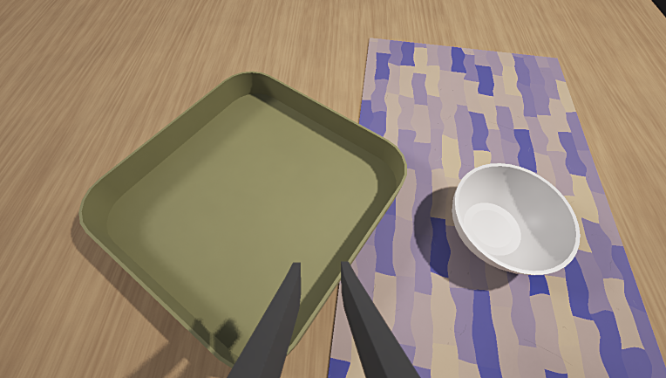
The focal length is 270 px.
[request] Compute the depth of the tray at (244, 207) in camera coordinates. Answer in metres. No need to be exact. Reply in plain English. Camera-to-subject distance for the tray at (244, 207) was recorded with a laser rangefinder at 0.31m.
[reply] Based on your figure, 0.31m.
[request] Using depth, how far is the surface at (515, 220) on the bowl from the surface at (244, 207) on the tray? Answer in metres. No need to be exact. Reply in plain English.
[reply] I get 0.31m.
